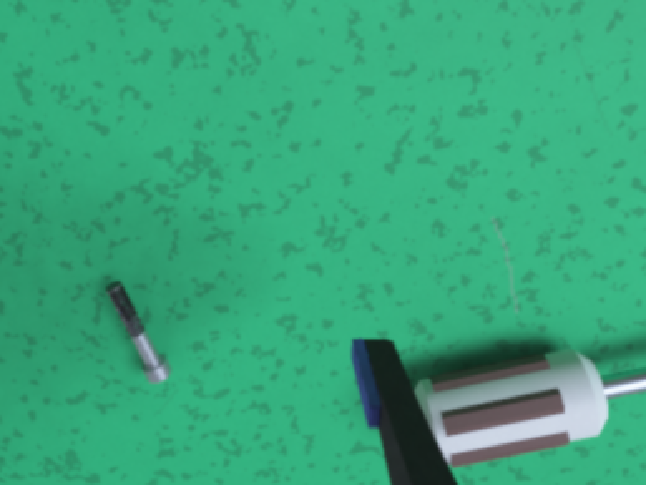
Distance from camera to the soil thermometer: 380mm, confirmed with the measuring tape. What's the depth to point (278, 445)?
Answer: 222mm
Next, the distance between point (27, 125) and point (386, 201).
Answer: 78mm
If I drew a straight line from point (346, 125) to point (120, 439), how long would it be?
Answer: 99mm
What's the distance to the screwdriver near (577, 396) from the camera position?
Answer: 199mm
